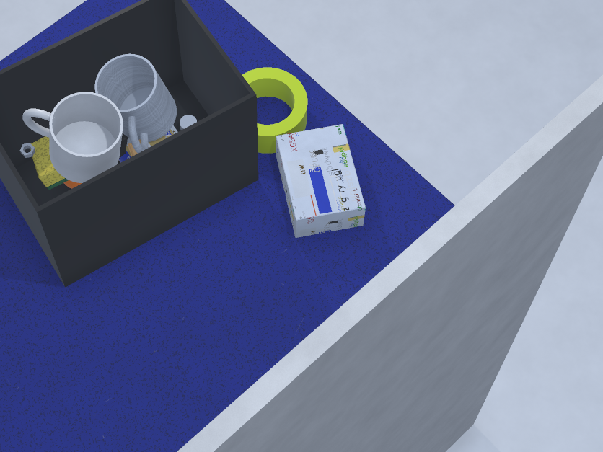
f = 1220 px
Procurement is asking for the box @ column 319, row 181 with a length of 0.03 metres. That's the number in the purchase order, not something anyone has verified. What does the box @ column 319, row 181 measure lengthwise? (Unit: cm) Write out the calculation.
Distance ≈ 163.4 cm
Endpoints: (308, 130), (332, 230)
Span in the image = √((332 - 308)² + (230 - 130)²) = 103 px
Actual span = distance × span in the image / focal length = 163.4 × 103 / 1220 = 13.8 cm
